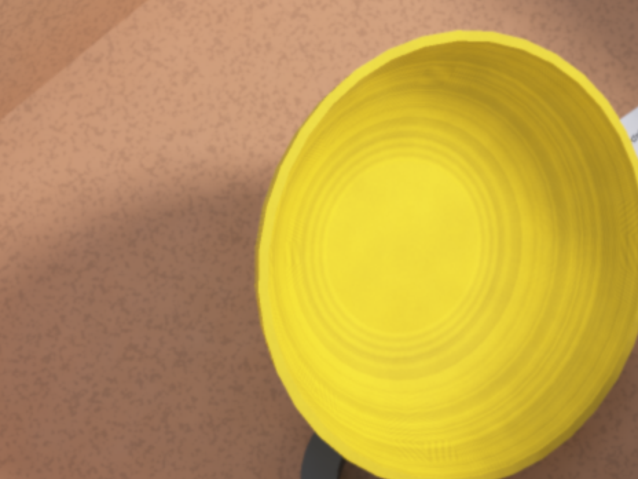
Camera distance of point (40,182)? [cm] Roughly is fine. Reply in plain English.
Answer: The range from the camera to point (40,182) is 57 cm.
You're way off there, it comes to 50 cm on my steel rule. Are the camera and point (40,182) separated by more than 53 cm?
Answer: no
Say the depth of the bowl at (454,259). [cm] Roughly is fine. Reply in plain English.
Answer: Along the camera's viewing axis, the bowl at (454,259) is 47 cm out.
